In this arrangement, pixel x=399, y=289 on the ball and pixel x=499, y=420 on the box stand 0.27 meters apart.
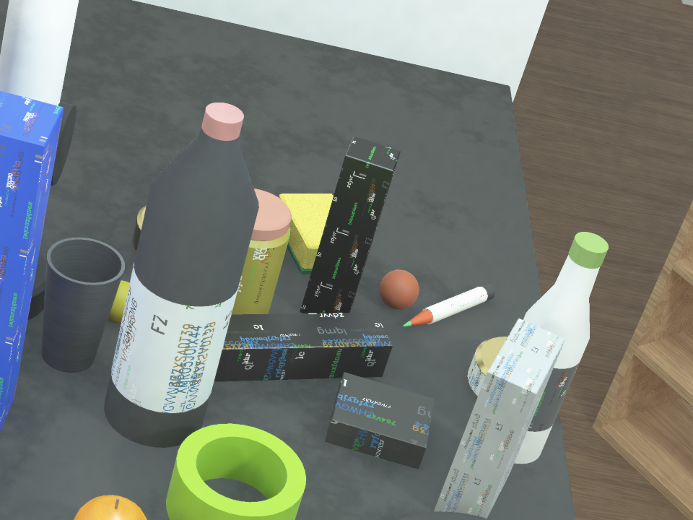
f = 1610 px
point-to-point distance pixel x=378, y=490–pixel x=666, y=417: 1.31 meters
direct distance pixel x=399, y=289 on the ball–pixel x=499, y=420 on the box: 0.27 meters
